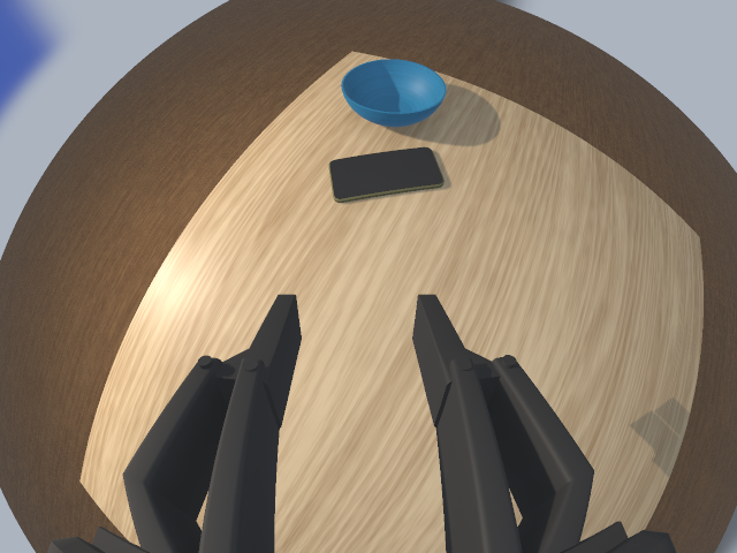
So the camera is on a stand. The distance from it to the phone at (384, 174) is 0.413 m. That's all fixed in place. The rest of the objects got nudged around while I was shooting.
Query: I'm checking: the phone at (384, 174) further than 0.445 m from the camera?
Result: Nope
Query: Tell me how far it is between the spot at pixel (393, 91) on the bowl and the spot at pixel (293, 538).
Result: ~0.757 m
